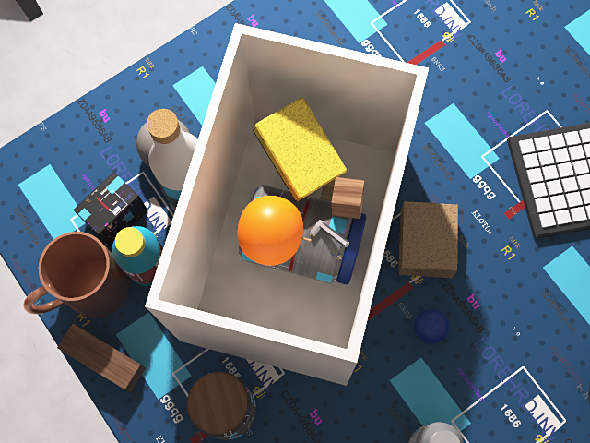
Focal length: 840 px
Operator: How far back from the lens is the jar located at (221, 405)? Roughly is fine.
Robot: 0.86 meters.
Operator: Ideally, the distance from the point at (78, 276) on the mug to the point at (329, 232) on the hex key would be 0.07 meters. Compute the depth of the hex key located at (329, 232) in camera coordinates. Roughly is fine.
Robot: 0.89 meters.
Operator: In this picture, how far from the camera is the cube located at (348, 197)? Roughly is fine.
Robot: 0.89 meters.
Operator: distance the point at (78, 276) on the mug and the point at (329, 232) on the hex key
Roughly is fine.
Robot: 0.32 meters.
